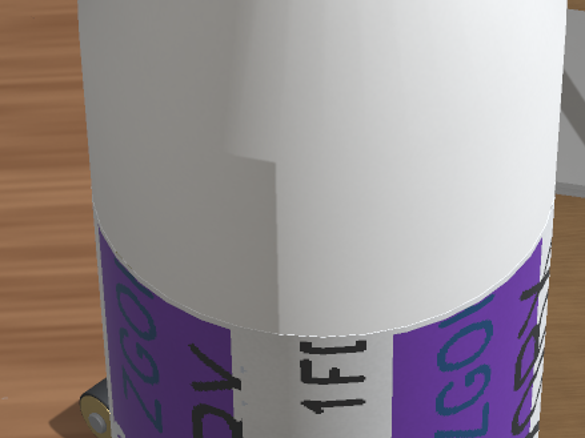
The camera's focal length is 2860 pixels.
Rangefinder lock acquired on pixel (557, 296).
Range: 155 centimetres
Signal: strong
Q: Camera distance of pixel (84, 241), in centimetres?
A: 54 centimetres.
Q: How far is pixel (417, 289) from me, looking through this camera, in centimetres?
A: 35 centimetres.
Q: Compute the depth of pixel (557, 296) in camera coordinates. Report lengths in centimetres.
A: 155 centimetres.
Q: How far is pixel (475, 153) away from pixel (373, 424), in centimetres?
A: 4 centimetres.
